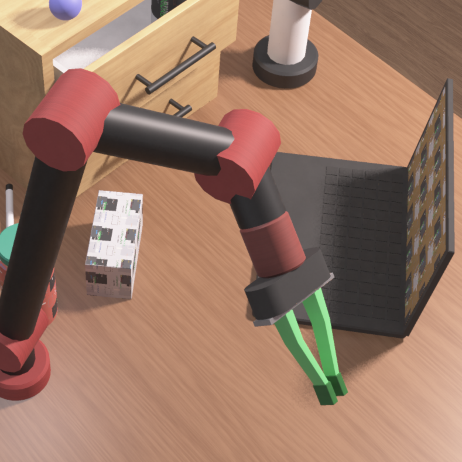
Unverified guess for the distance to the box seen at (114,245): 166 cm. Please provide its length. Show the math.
Distance ≈ 159.7 cm
Endpoints: (106, 296), (121, 192)
Apparent span = √((121 − 106)² + (296 − 192)²) = 105 px
Focal length ≈ 1150 px
Real span = distance × apparent span / focal length = 159.7 × 105 / 1150 = 14.6 cm
